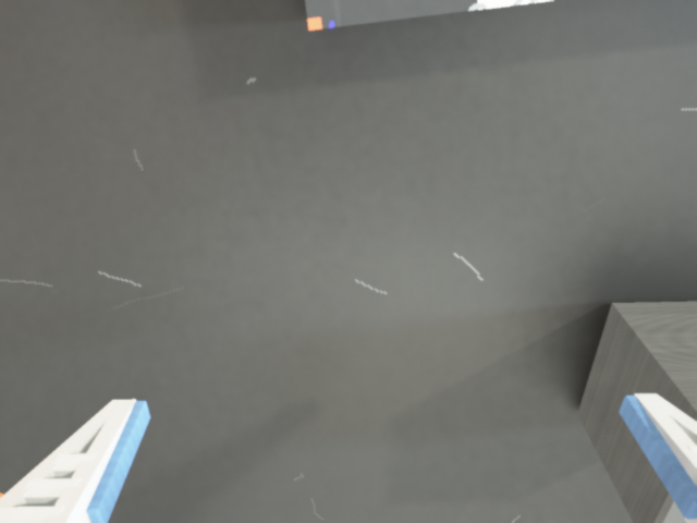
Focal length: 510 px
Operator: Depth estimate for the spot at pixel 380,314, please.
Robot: 16.5 centimetres
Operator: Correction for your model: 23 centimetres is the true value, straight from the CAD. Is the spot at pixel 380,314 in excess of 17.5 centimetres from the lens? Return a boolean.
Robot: true
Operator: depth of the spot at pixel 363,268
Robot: 21.7 centimetres
